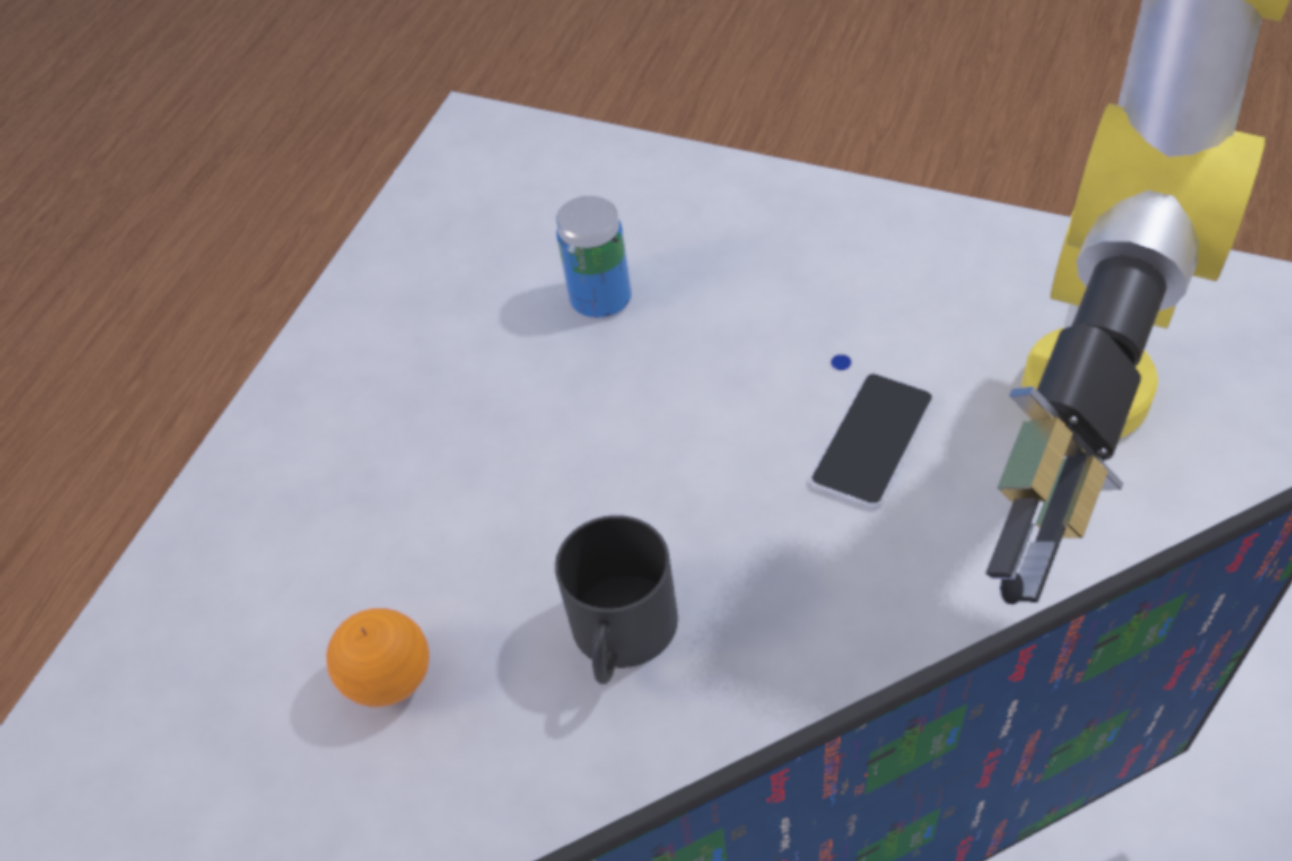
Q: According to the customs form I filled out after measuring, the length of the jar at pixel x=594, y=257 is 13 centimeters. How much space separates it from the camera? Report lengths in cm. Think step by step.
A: Physical span = 13.0 cm (from the question)
Endpoints: (582, 196), (606, 316)
Span in the image = √((606 - 582)² + (316 - 196)²) = 122 px
Focal length ≈ 1280 px
Distance from the camera = focal length · physical span / span in the image = 1280 · 13.0 / 122 = 136.4 cm
